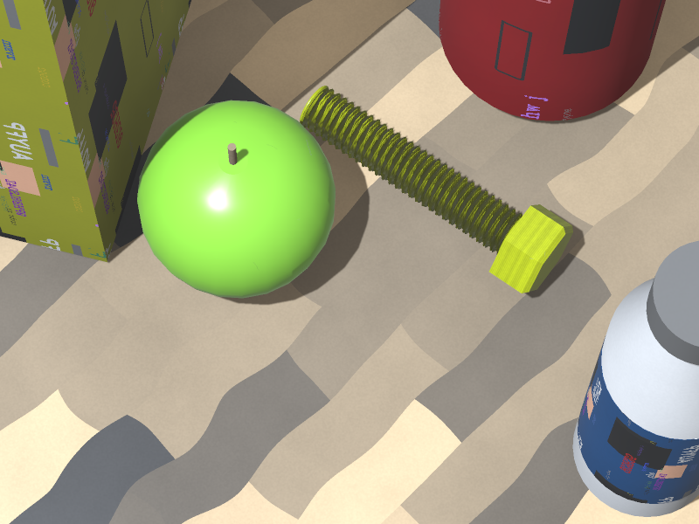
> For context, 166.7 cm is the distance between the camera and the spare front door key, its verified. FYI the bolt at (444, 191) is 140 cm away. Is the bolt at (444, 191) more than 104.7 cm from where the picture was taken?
yep
